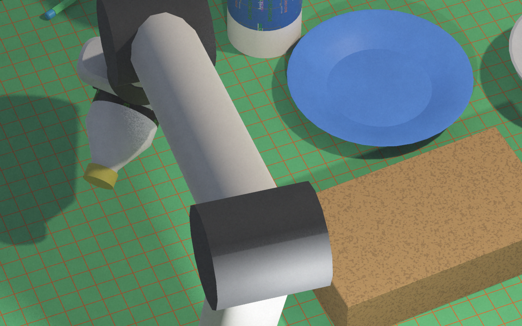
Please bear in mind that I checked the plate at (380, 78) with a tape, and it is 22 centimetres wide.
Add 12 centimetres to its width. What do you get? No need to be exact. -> That comes to 34 centimetres.
